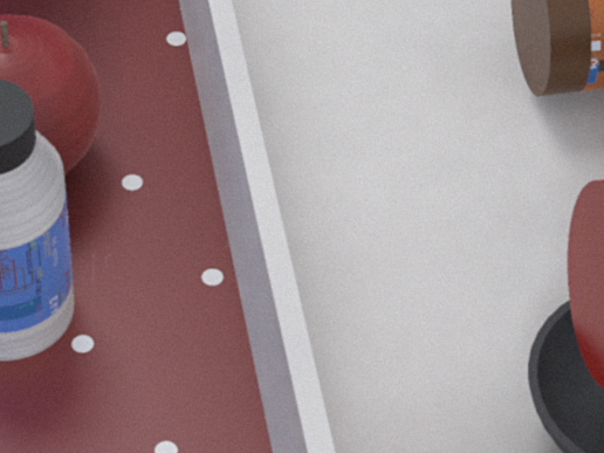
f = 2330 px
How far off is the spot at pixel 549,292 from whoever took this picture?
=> around 0.799 meters
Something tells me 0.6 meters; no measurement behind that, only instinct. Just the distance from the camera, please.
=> around 0.799 meters
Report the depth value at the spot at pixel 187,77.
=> around 0.865 meters
